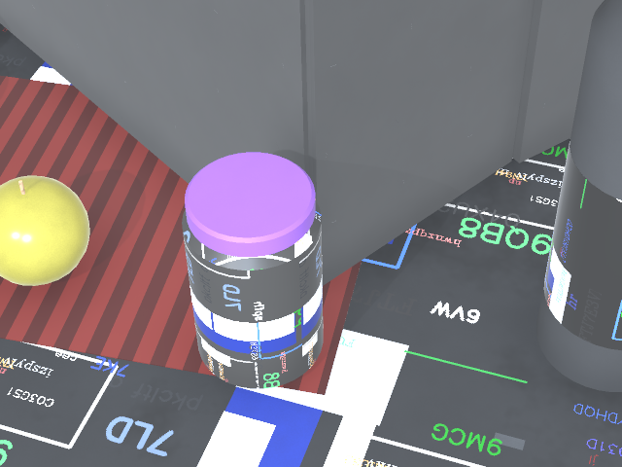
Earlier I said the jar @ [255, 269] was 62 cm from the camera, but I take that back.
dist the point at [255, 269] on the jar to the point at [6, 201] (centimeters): 20
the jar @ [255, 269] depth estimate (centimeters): 65
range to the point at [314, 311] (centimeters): 70
